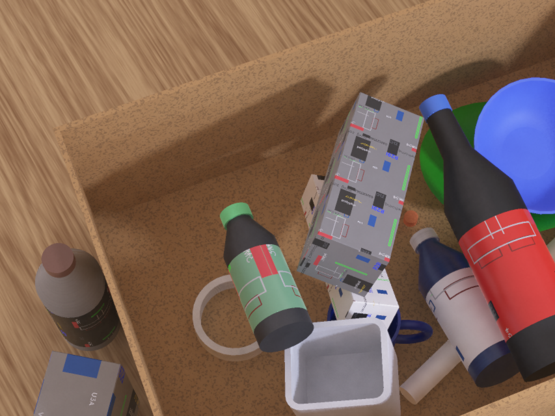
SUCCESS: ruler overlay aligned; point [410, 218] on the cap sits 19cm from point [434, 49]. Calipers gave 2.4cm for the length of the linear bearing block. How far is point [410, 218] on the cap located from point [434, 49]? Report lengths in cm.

19cm

